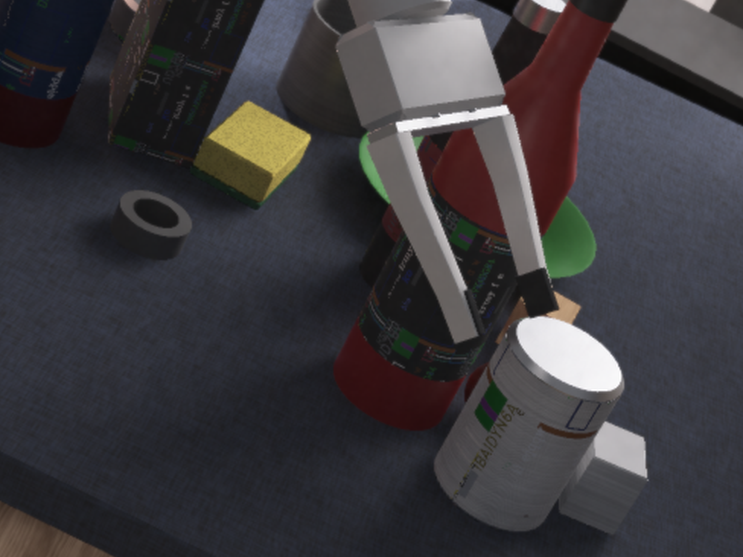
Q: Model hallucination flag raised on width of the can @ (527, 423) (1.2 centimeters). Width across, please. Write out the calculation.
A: Distance from the camera ≈ 108.8 cm
Edges: (472, 393), (582, 456)
Apparent span = √((582 - 472)² + (456 - 393)²) = 127 px
Focal length ≈ 1890 px
Physical span = distance from the camera × apparent span / focal length = 108.8 × 127 / 1890 = 7.3 cm
